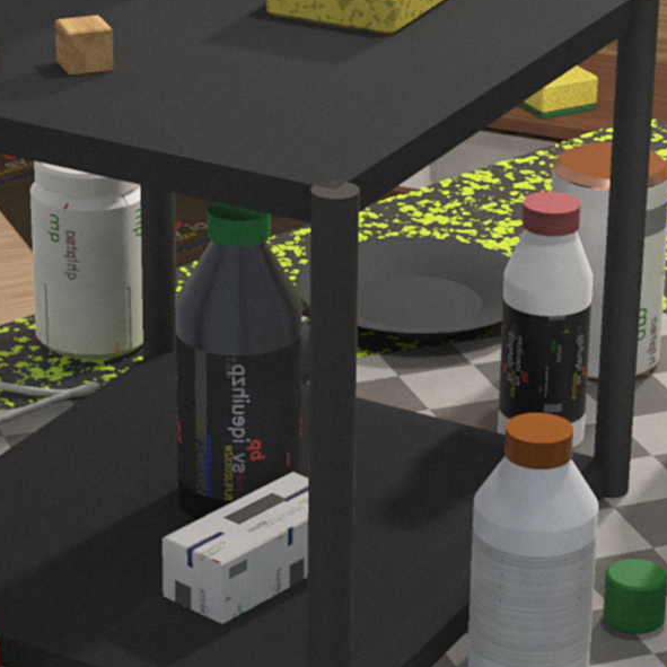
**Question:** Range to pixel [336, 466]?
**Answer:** Approx. 1113mm.

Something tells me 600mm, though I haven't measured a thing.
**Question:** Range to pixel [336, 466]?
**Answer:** Approx. 1113mm.

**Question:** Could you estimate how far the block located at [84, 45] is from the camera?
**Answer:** Approx. 1187mm.

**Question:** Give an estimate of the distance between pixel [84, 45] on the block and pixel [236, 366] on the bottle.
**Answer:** Approx. 197mm.

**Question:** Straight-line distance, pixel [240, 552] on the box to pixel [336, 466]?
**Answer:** Approx. 160mm.

